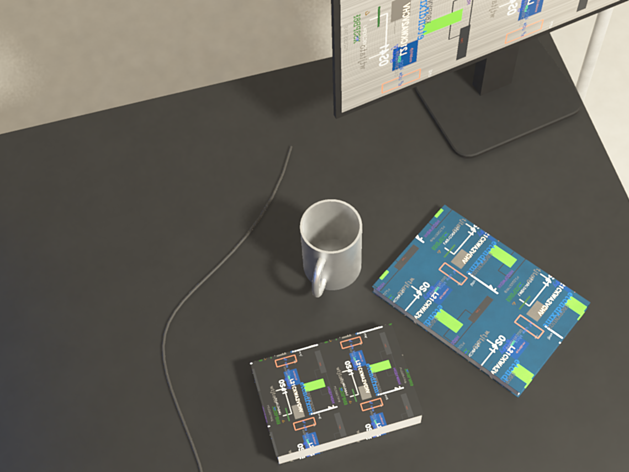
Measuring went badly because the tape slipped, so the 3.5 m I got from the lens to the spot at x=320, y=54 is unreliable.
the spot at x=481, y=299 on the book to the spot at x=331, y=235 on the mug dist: 0.23 m
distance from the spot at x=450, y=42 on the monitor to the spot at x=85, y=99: 1.34 m
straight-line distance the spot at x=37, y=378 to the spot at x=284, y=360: 0.34 m
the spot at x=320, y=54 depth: 2.66 m
